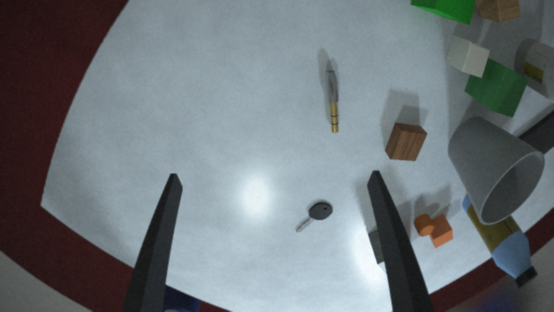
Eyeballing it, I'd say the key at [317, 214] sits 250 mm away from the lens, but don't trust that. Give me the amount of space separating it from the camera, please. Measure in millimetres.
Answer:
280 mm
